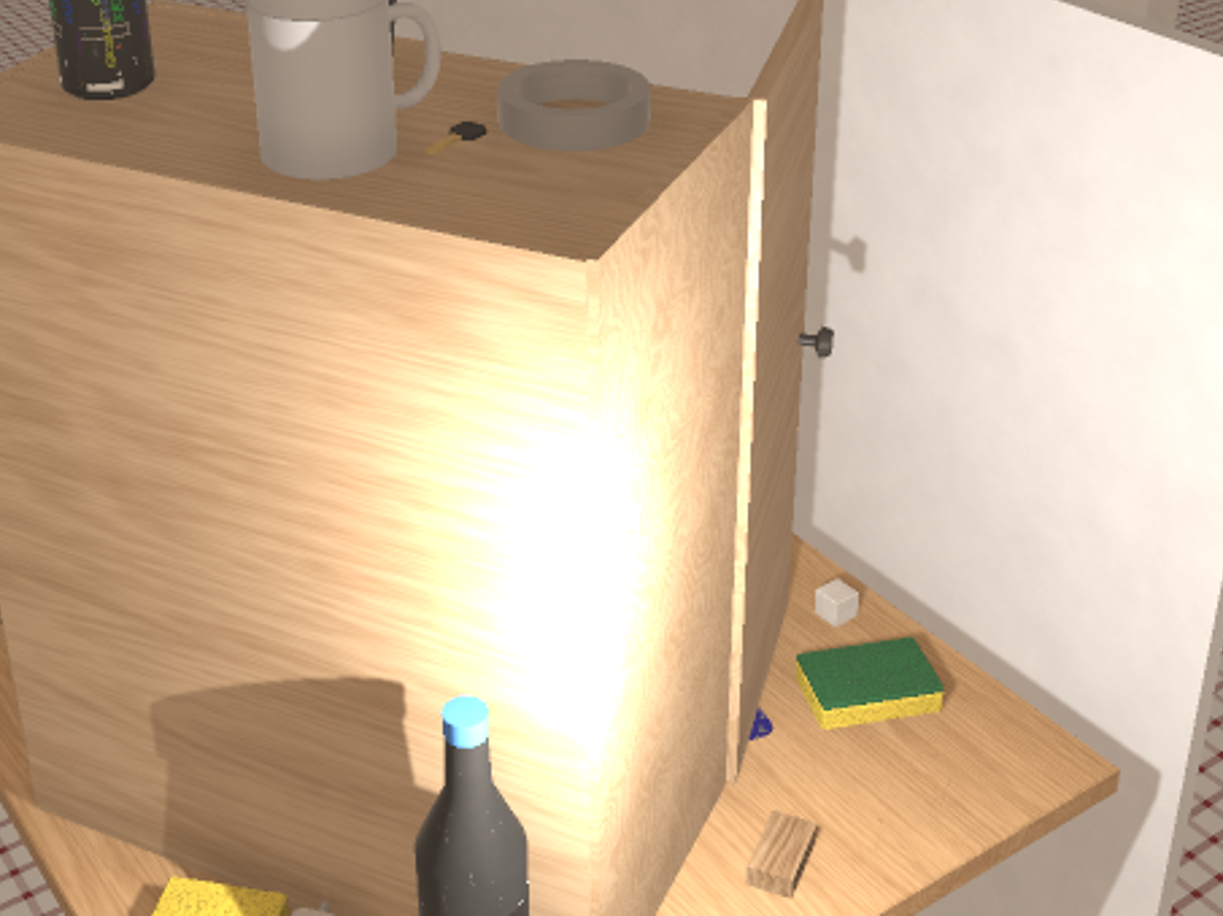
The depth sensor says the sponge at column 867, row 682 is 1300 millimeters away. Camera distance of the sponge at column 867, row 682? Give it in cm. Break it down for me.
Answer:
Distance from the camera ≈ 130.0 cm (given)
Answer: 130.0 cm
